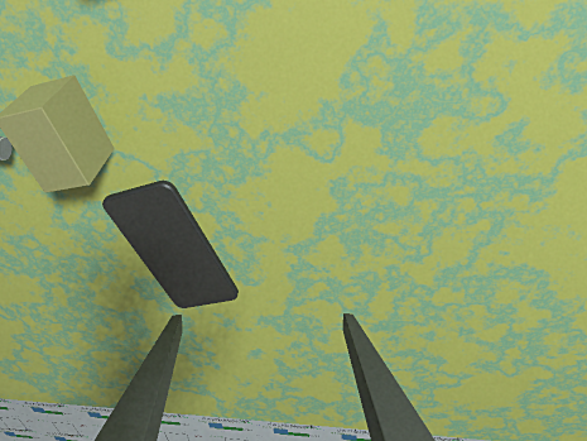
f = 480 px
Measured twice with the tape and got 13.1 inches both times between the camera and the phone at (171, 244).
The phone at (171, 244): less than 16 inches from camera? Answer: Yep
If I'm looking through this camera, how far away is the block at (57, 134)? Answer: The depth of the block at (57, 134) is 9.4 inches.
